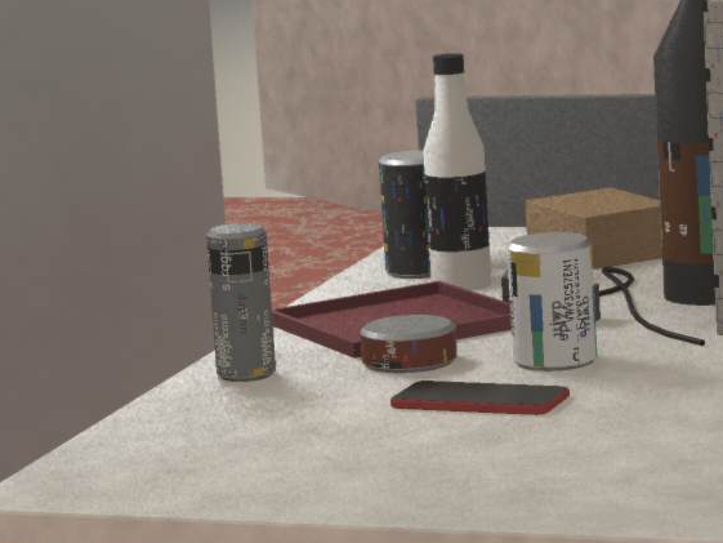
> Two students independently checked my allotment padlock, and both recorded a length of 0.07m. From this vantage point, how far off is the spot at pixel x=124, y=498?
around 2.24m
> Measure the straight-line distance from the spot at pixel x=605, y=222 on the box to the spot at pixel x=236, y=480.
around 0.8m
